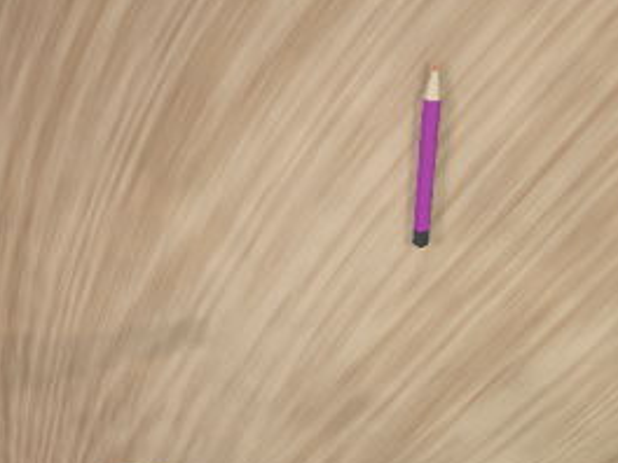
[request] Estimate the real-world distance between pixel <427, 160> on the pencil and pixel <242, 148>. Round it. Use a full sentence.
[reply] The vector from pixel <427, 160> on the pencil to pixel <242, 148> has a length of 8 cm.
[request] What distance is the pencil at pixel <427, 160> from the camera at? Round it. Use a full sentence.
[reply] Seen from the camera, the pencil at pixel <427, 160> lies at a depth of 21 cm.
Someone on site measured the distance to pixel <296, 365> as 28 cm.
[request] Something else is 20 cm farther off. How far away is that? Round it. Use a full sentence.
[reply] It works out to 48 cm.
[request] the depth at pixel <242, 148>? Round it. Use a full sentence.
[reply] In camera coordinates, pixel <242, 148> has a depth of 22 cm.
